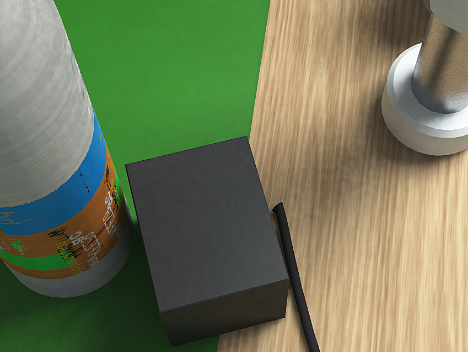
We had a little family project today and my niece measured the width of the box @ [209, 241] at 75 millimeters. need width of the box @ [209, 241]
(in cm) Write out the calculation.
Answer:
Actual size: about 7.5 cm (as stated)
There's nothing to calculate: the width is 7.5 cm.
